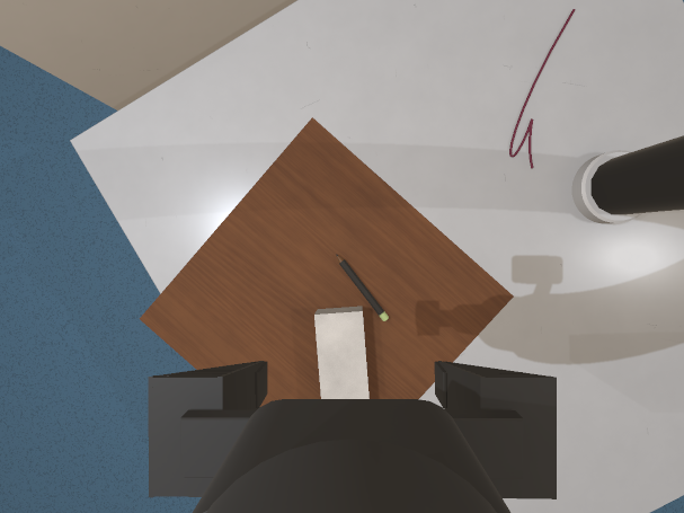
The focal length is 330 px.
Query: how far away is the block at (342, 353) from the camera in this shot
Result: 40.5 cm.
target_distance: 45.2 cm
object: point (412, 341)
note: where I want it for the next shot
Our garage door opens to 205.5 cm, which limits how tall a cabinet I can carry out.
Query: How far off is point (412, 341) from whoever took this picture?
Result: 43.4 cm.
